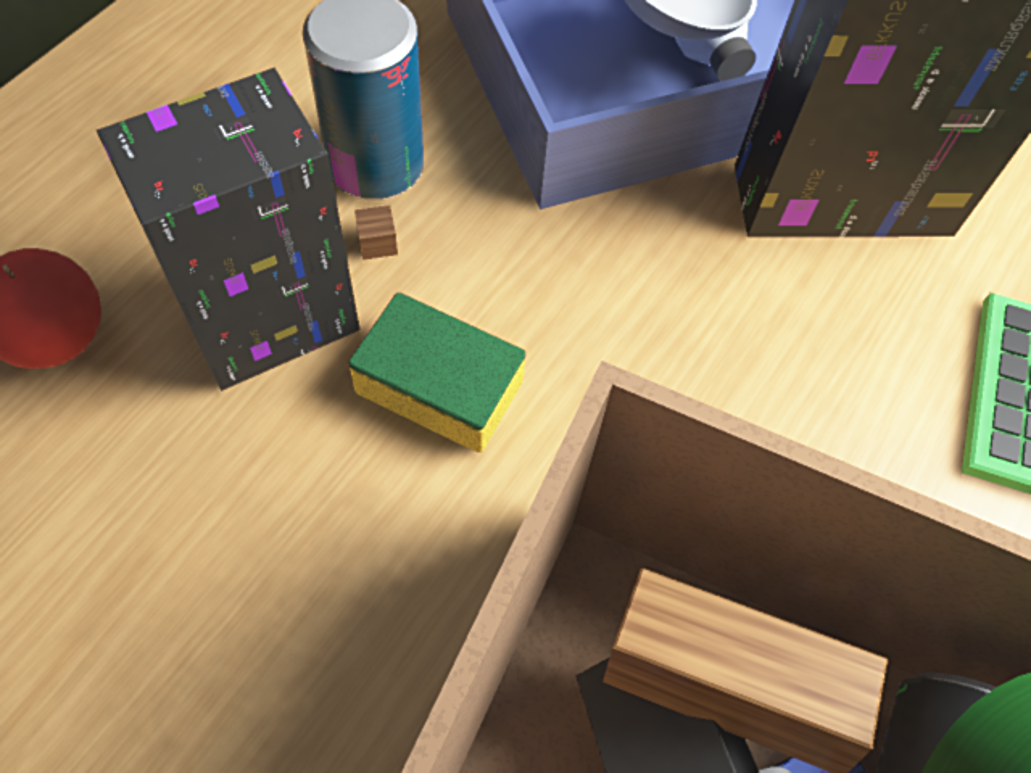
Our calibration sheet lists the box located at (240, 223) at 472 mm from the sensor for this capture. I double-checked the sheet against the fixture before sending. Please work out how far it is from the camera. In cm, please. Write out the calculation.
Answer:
Depth ≈ 47.2 cm (your figure)
There's nothing to calculate: the depth is 47.2 cm.
